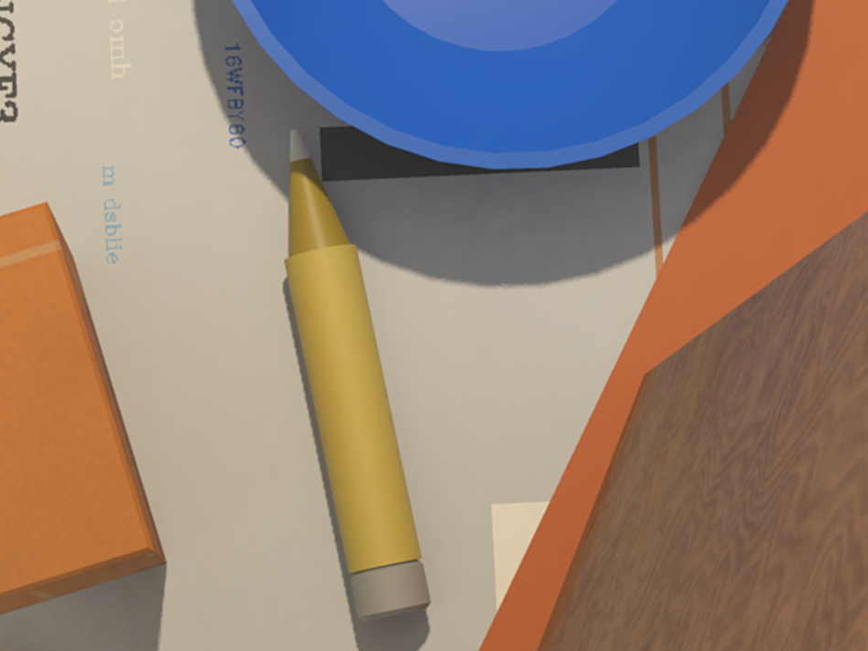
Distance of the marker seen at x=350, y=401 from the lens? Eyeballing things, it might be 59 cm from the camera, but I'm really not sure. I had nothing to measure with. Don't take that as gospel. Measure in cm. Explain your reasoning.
True size ≈ 1.4 cm
Edge pixels: (309, 379), (380, 364)
Size in the image = √((380 − 309)² + (379 − 364)²) = 73 px
Focal length ≈ 3300 px
Distance from the camera = focal length × true size / size in the image = 3300 × 1.4 / 73 = 63.3 cm
